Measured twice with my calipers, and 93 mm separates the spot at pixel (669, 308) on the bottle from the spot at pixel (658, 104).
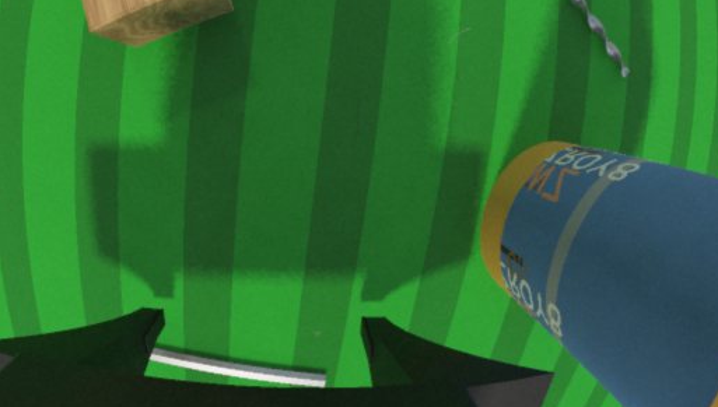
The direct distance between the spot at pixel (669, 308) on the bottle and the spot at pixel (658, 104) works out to 93 mm.
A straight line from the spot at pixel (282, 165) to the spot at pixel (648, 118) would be 112 mm long.
